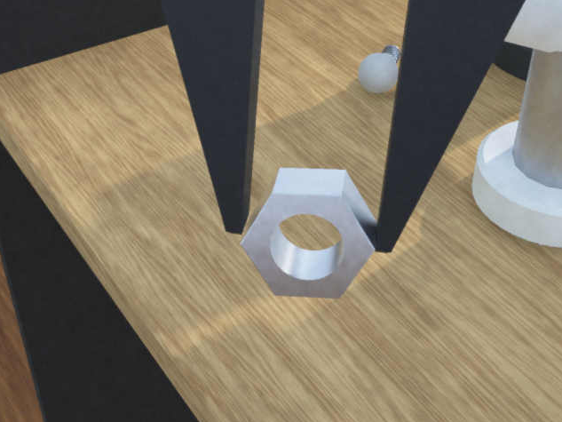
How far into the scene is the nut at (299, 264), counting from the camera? 10.3 inches
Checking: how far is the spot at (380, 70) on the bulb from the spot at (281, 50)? 4.8 inches
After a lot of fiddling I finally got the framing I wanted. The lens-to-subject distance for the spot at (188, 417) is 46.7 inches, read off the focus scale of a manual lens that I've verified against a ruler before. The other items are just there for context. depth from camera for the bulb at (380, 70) 28.6 inches
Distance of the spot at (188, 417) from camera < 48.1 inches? yes
